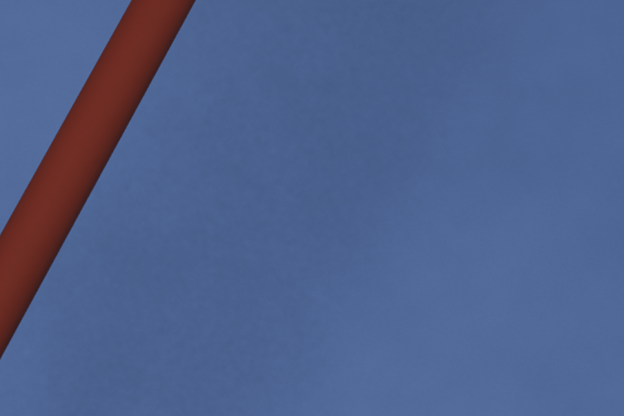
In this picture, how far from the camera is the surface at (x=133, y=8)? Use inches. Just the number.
22.9
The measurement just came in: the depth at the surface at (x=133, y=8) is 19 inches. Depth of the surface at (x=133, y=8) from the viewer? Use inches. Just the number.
19
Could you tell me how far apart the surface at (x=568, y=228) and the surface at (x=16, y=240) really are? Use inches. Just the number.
8.4
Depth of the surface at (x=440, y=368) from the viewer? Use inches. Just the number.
24.1
